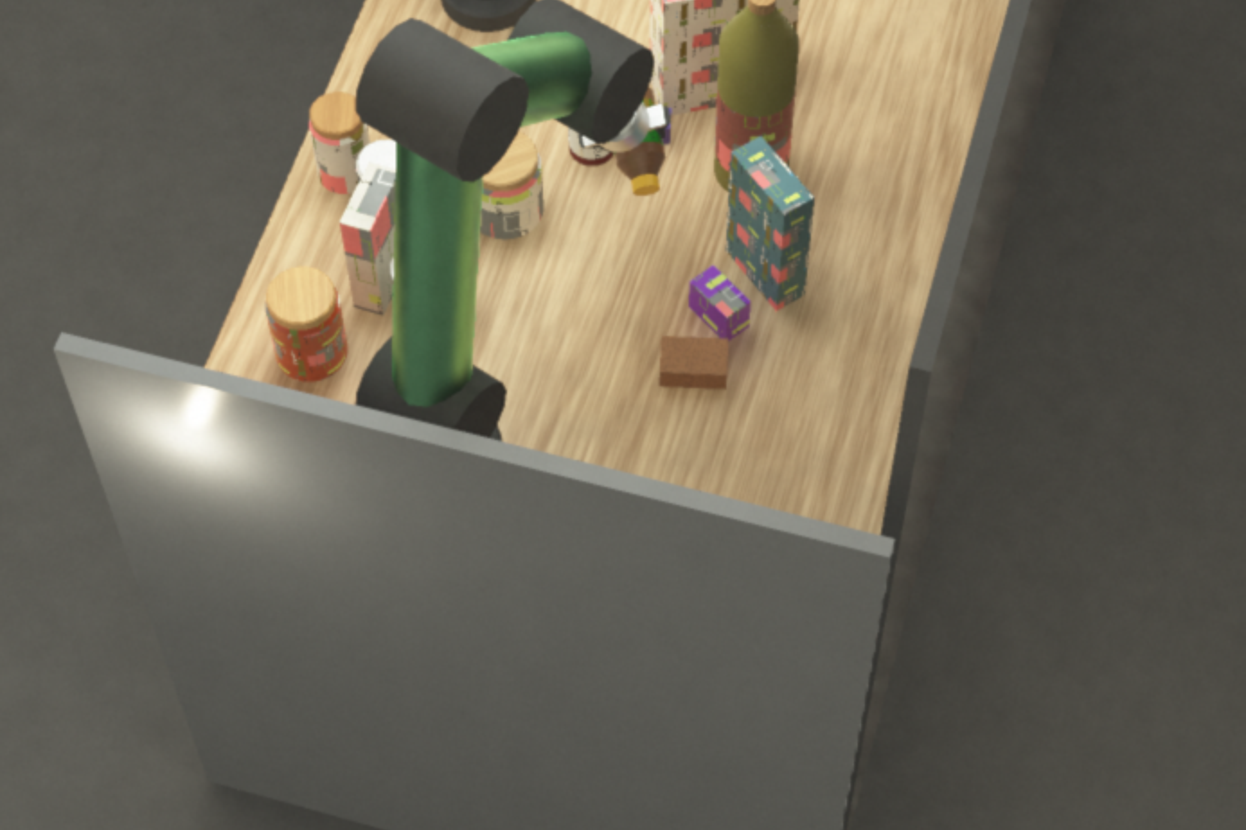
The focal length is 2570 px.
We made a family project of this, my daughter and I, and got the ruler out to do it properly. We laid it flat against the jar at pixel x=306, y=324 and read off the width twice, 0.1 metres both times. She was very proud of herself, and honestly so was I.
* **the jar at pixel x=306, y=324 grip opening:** 0.1 metres
